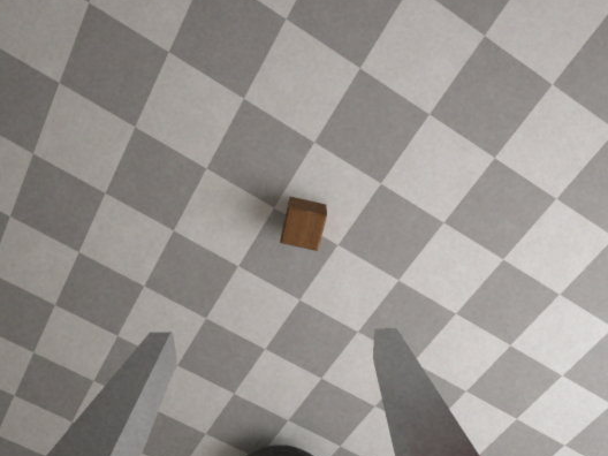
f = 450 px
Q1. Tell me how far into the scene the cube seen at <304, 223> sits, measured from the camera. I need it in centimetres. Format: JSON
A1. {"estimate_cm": 31.3}

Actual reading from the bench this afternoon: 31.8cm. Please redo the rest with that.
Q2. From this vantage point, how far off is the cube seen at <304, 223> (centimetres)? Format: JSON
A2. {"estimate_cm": 31.8}

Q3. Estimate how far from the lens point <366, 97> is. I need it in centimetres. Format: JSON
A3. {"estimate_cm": 31.5}

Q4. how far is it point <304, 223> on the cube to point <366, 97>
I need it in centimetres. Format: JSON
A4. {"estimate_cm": 9.8}

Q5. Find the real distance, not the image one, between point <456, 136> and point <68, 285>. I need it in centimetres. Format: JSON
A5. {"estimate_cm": 33.1}

